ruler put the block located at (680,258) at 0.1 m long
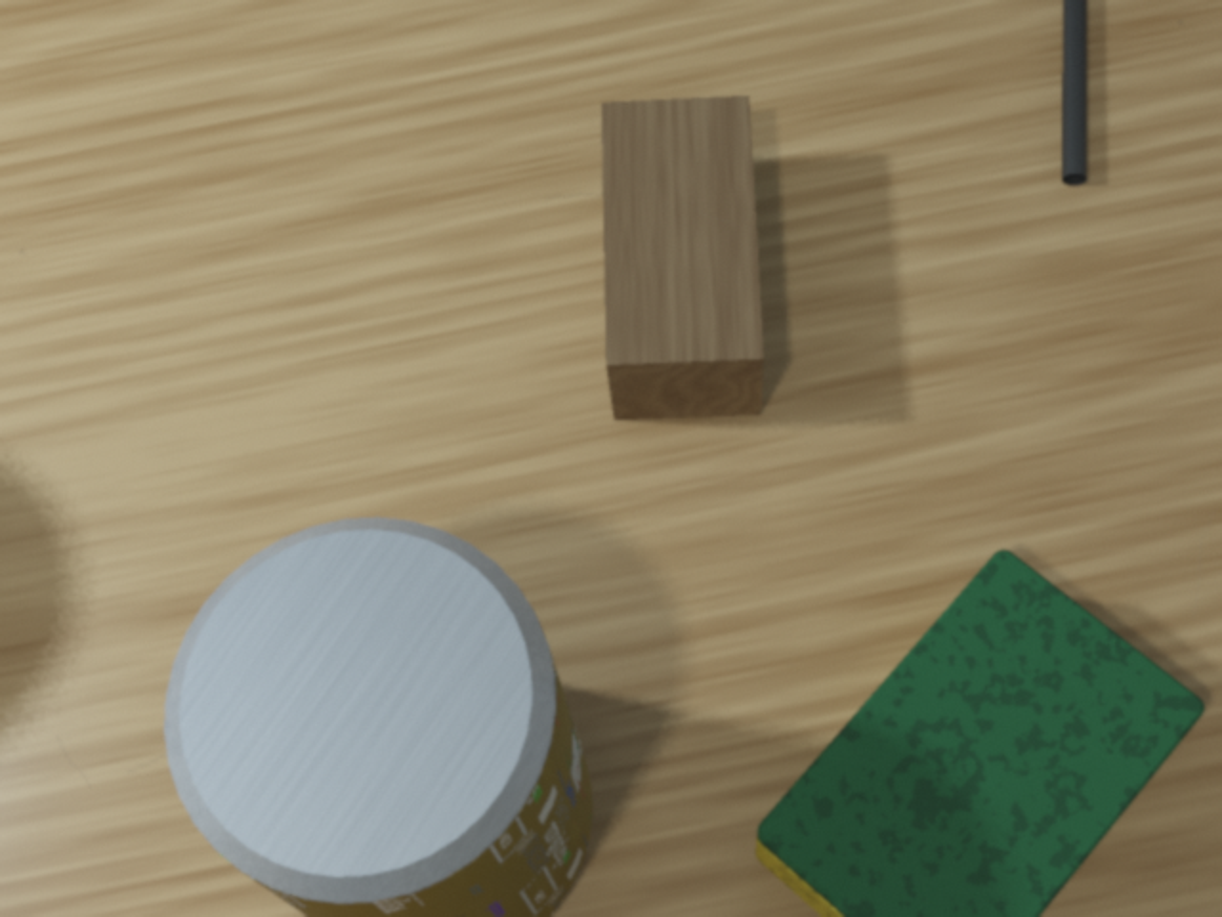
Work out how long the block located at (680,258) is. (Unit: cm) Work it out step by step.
True size = 10.0 cm (your figure)
So the length is 10.0 cm.
